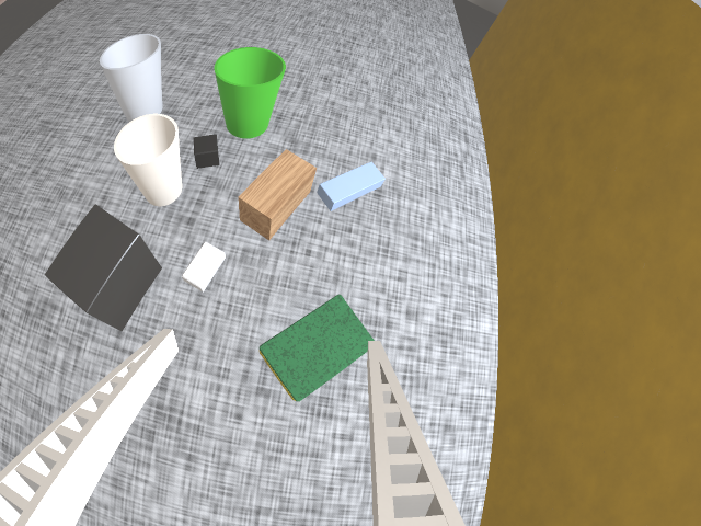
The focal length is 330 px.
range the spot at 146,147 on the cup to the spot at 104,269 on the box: 16.1 centimeters.
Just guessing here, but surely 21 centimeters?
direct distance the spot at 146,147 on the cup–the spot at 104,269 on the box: 16.1 centimeters.
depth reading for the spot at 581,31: 51 centimeters.
